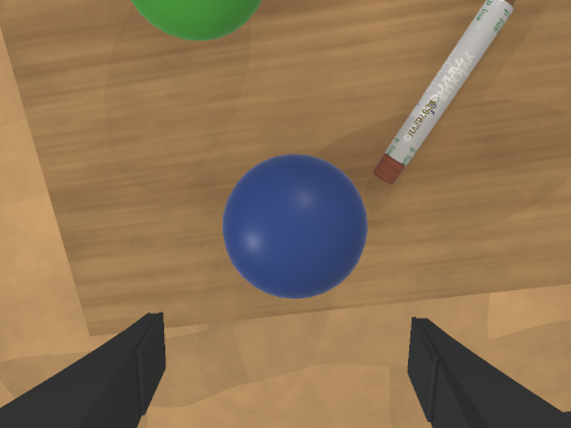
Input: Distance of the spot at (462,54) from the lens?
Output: 239 mm
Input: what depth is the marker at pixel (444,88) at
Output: 243 mm
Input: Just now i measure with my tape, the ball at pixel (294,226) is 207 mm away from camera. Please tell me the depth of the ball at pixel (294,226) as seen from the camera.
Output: 207 mm
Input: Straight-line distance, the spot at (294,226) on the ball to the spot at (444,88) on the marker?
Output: 108 mm
